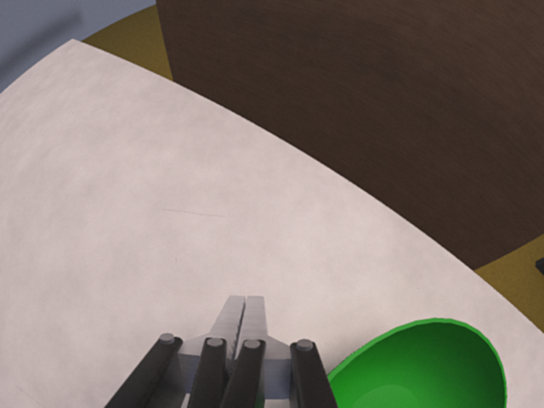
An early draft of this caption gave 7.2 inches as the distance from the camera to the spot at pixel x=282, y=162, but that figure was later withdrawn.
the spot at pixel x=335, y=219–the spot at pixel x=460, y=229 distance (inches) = 22.4
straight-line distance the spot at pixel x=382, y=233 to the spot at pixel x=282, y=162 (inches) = 4.9
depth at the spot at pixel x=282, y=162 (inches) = 10.3
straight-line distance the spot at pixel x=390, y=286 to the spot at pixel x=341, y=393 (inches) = 4
